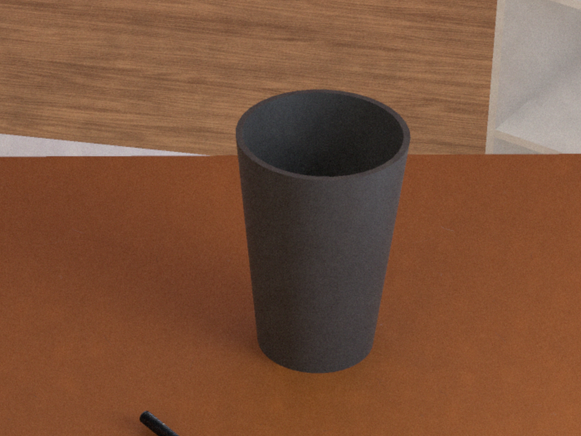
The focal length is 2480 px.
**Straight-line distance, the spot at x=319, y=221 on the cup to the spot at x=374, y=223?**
Close to 27 mm.

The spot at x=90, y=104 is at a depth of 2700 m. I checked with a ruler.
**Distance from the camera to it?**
That 2700 m doesn't fit this picture. I'd estimate 2679 mm.

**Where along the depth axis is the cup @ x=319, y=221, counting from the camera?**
I'd estimate 1067 mm.

